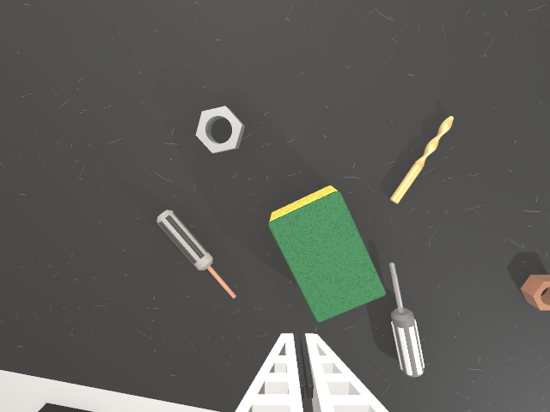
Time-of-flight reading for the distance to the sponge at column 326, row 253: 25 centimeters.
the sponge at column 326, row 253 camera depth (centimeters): 25
